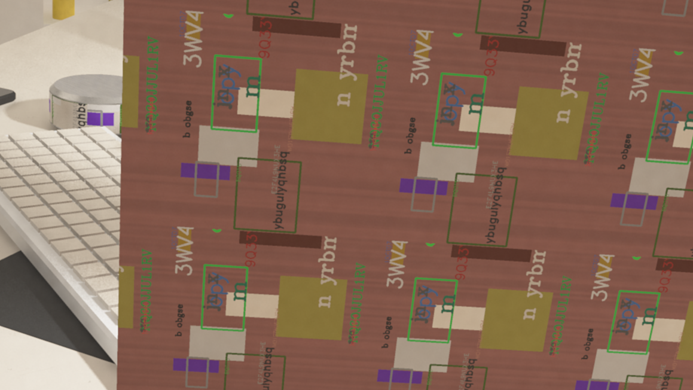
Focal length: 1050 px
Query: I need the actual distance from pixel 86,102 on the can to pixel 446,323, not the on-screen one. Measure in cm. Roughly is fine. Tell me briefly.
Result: Around 58 centimeters, point to point.
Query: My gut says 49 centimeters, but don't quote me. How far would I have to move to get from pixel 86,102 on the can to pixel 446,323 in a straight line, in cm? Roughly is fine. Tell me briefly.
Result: Approximately 58 centimeters.
